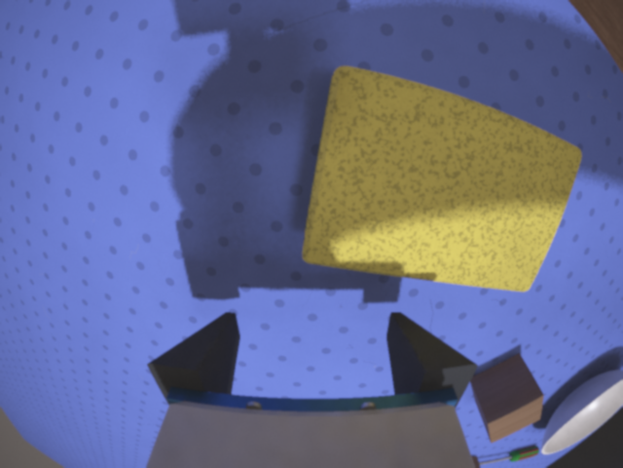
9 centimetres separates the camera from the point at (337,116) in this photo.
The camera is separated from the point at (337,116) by 9 centimetres.
